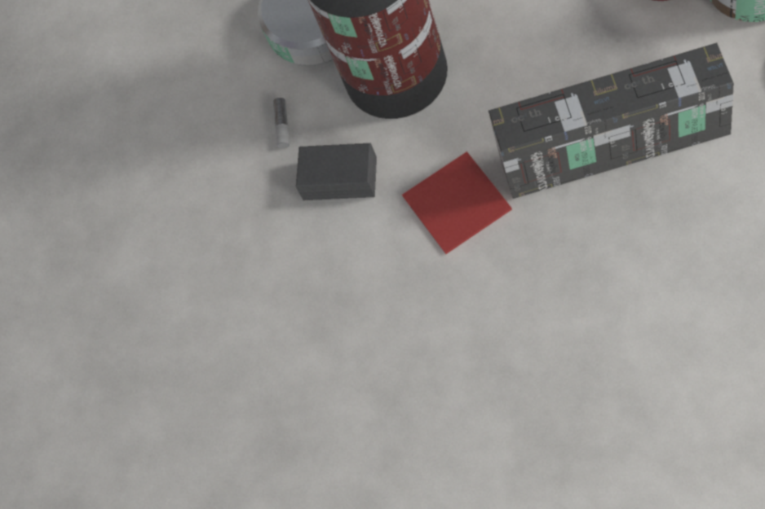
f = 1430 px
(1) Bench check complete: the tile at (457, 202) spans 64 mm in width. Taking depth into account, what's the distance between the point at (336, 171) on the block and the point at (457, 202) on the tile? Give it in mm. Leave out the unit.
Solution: 100
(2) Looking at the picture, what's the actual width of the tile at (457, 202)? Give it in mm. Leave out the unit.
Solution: 64
